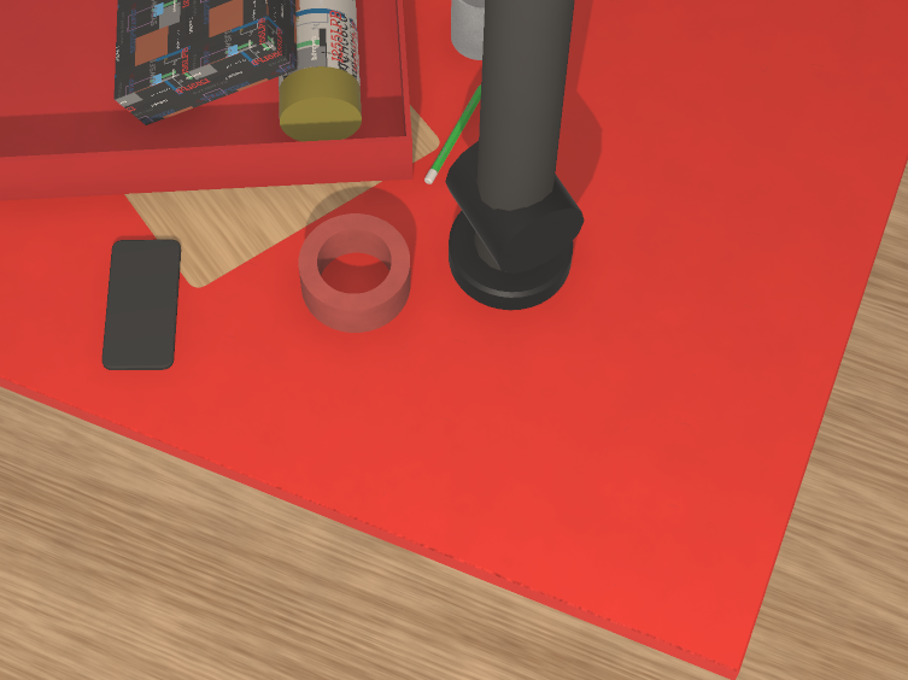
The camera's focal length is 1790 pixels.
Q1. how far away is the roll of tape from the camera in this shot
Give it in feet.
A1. 6.1

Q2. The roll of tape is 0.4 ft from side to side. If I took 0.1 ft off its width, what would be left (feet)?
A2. 0.3

